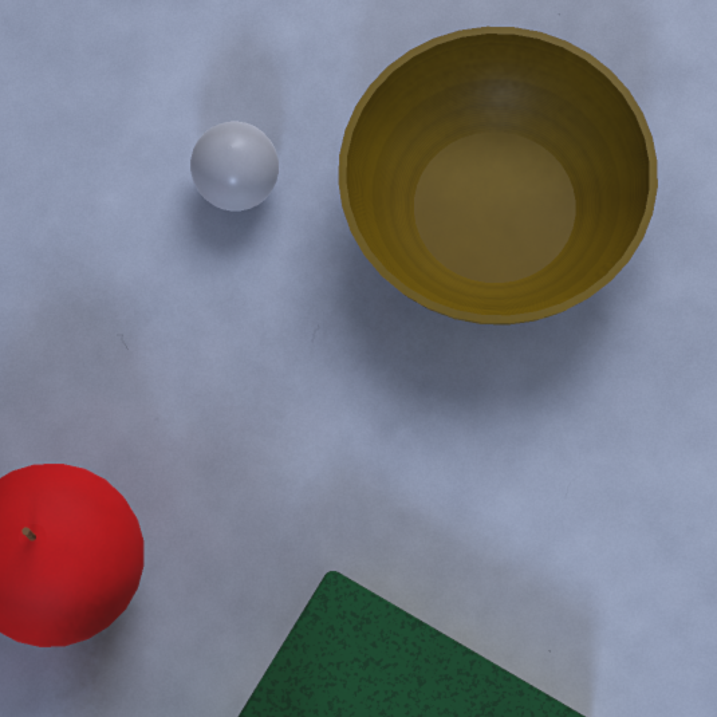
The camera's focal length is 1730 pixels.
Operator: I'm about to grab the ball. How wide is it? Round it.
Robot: It measures about 0.03 meters.
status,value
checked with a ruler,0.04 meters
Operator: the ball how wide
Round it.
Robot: I'll go with the given 0.04 meters.
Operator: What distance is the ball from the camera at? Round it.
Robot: 0.79 meters from the camera.
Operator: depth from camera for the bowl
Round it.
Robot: The depth is 0.83 meters.
